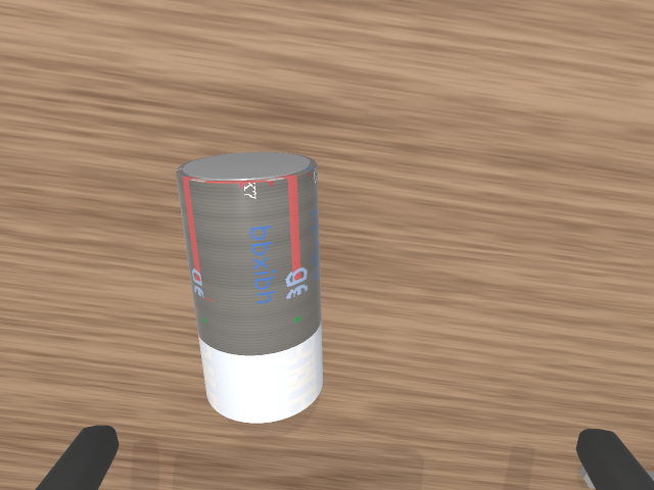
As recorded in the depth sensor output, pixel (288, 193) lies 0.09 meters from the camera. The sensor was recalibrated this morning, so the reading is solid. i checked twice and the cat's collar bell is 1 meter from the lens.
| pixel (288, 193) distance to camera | 0.09 meters. |
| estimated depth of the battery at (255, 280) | 0.09 meters. |
